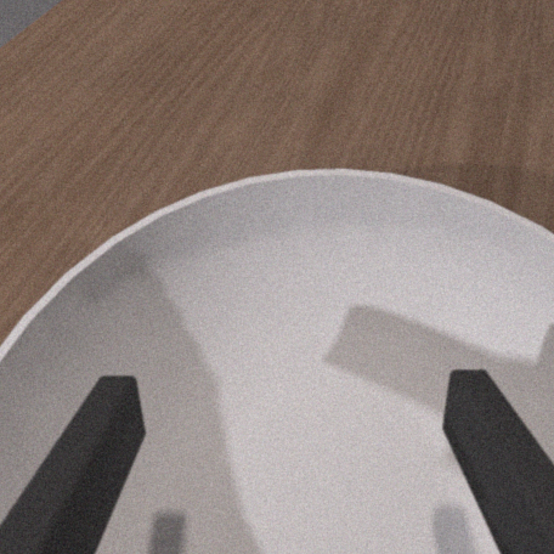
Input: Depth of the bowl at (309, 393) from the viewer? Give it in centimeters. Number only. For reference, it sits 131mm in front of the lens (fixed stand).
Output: 13.1
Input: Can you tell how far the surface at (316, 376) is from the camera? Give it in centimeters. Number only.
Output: 13.4
